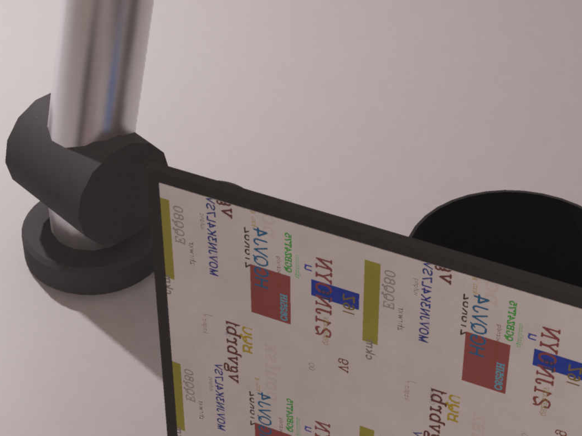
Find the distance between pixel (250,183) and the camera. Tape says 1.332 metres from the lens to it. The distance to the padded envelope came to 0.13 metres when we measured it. The depth is 1.332 metres.
